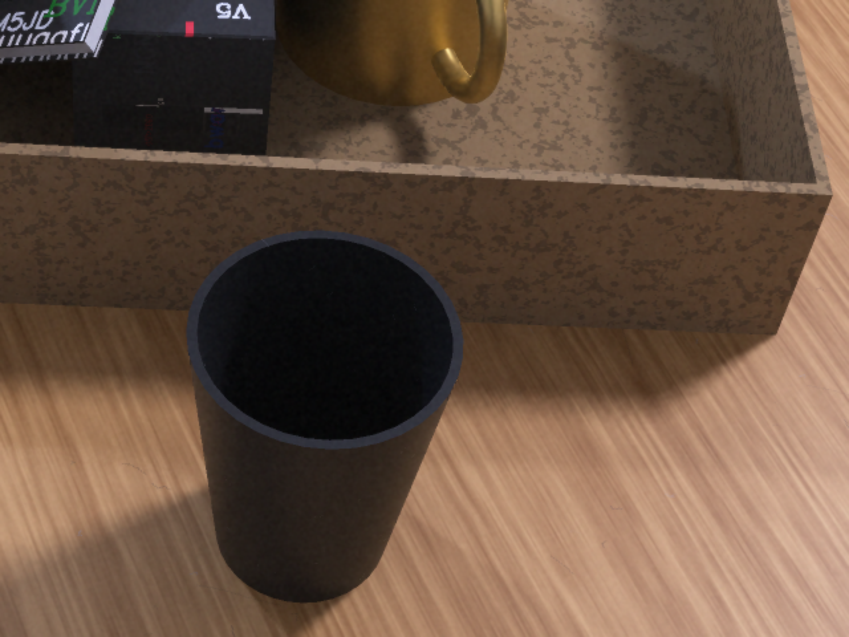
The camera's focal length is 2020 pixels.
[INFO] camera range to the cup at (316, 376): 63.6 centimeters
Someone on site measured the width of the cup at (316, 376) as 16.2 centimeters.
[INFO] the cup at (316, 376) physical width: 16.2 centimeters
